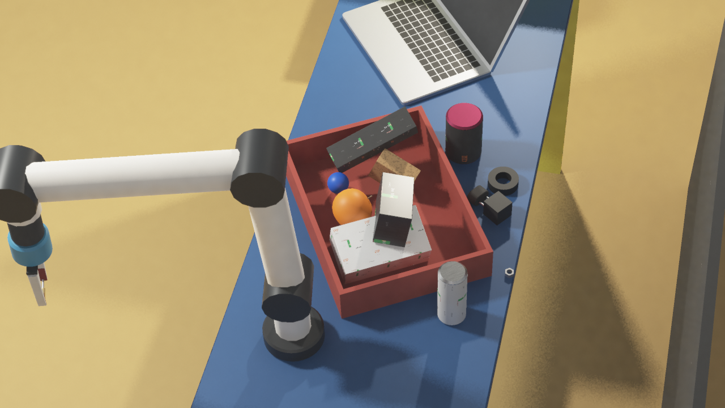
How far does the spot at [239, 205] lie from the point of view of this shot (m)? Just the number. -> 3.73
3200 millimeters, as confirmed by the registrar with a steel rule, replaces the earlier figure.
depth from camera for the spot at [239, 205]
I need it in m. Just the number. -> 3.2
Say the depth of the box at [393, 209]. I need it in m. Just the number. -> 2.27
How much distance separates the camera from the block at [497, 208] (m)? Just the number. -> 2.38
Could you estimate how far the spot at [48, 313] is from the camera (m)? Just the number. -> 3.03
